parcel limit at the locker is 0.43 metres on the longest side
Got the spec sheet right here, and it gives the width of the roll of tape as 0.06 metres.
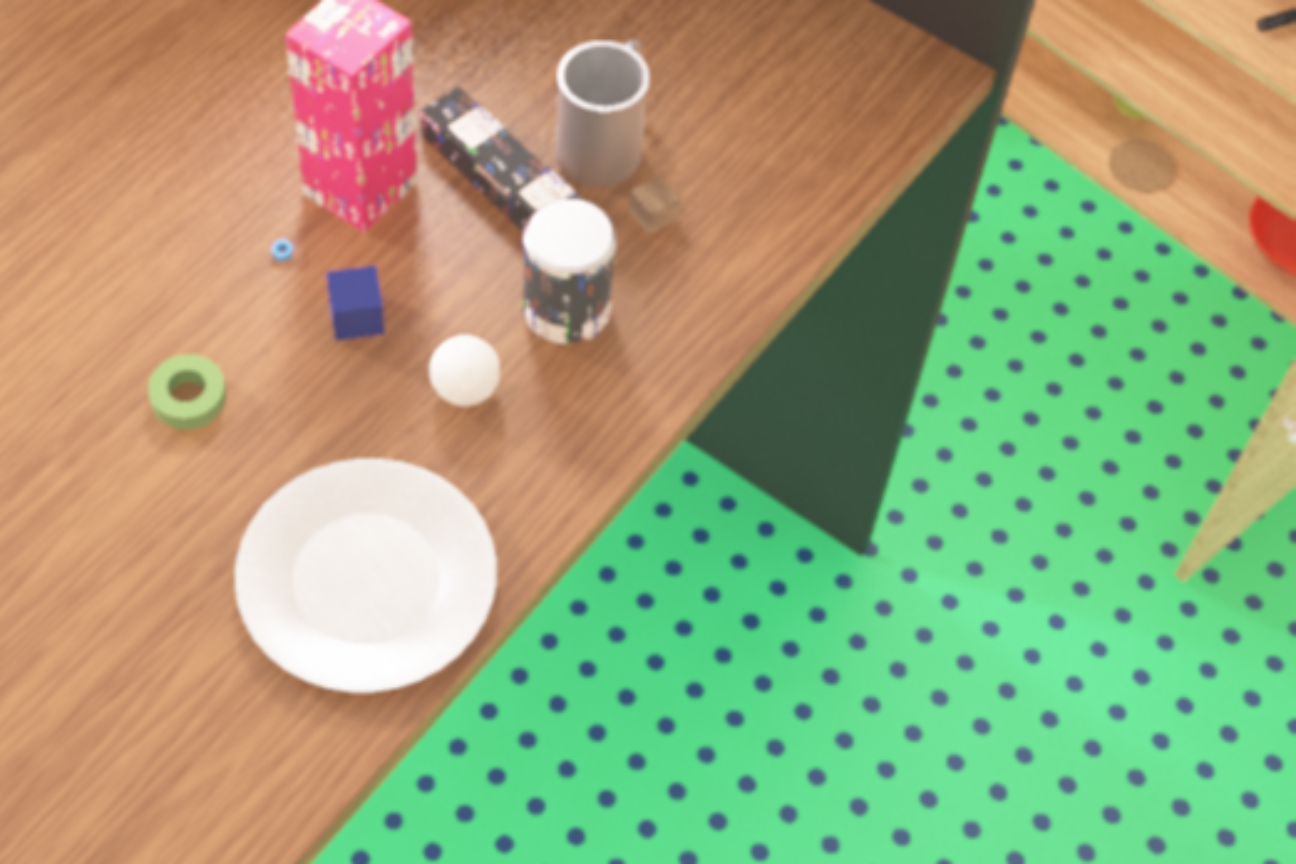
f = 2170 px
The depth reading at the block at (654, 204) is 1.84 metres.
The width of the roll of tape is 0.06 metres.
